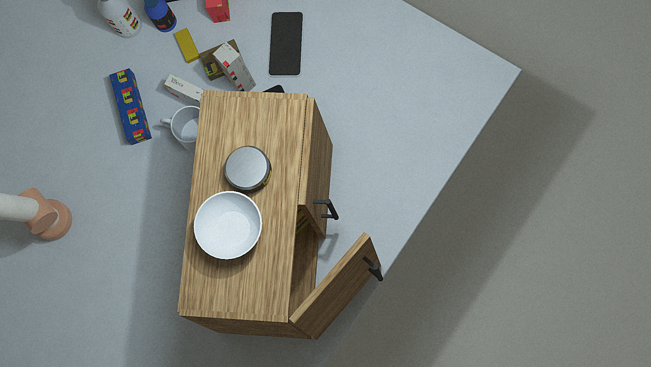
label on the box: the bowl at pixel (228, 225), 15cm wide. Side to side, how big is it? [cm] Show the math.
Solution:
Actual size ≈ 15.0 cm (your figure)
No estimate is needed, so the answer is 15.0 cm.
